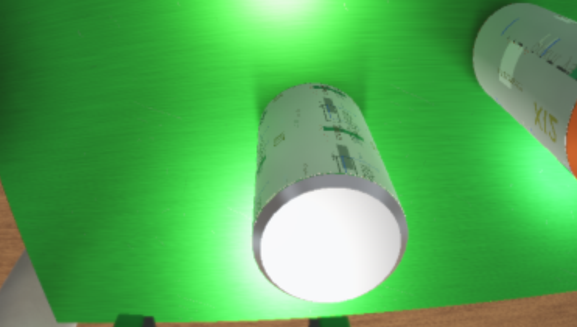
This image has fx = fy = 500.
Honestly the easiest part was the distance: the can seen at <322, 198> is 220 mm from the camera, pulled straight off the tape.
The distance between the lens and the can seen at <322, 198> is 220 mm.
